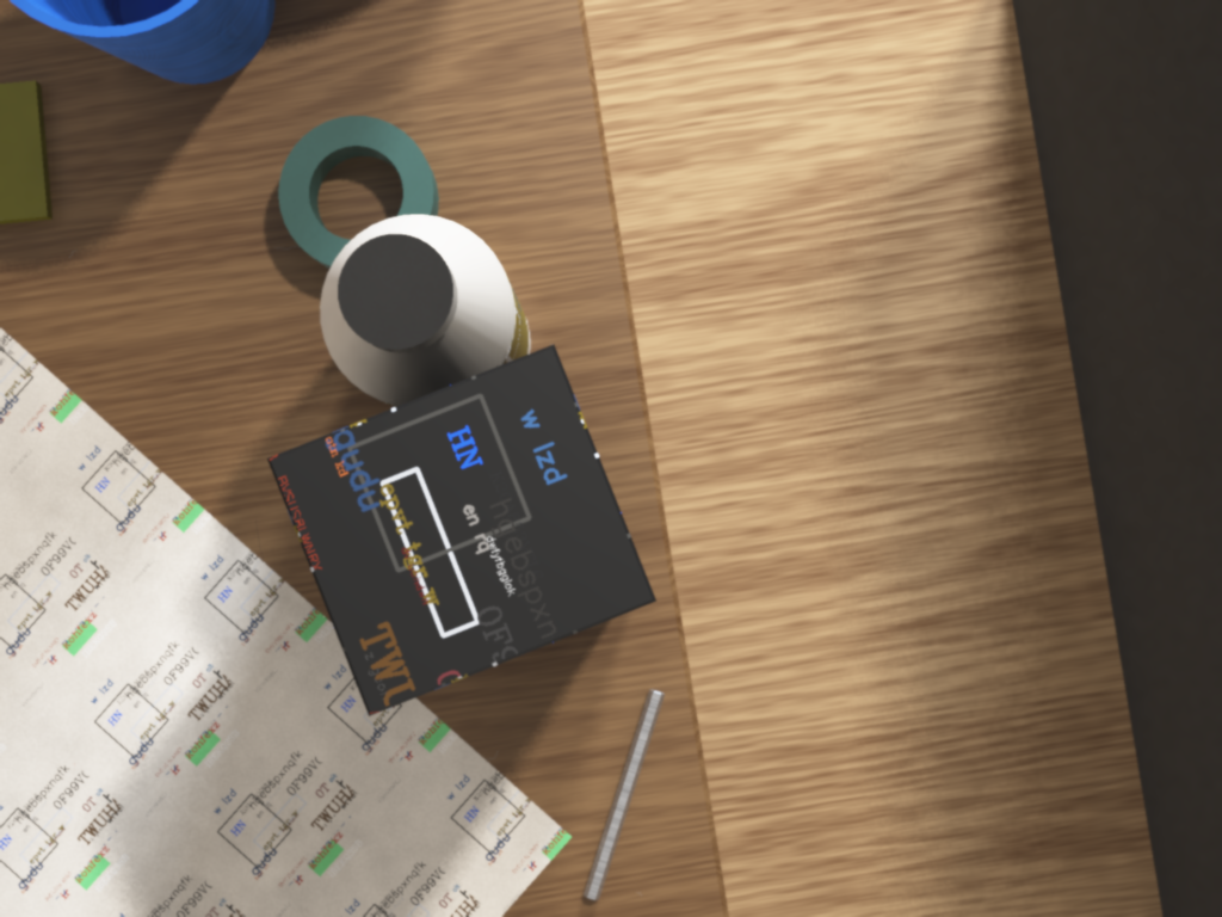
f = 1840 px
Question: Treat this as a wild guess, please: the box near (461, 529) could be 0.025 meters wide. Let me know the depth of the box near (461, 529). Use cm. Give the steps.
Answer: Actual span ≈ 7.4 cm
Opposite edges: (318, 587), (604, 472)
Span in pixels = sqrt((604 - 318)^2 + (587 - 472)^2) = 308 px
Depth = focal length * actual span / span in pixels = 1840 * 7.4 / 308 = 44.2 cm
